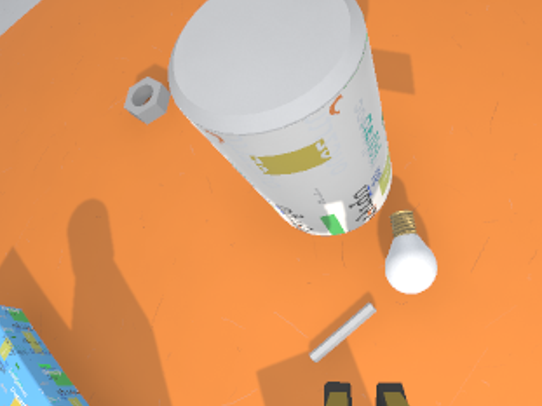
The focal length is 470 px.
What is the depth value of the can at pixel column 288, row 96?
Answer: 13 centimeters
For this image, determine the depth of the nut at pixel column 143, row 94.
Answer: 30.7 centimeters
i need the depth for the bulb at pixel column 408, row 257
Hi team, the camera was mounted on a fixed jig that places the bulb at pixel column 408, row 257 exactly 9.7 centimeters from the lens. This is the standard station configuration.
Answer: 9.7 centimeters
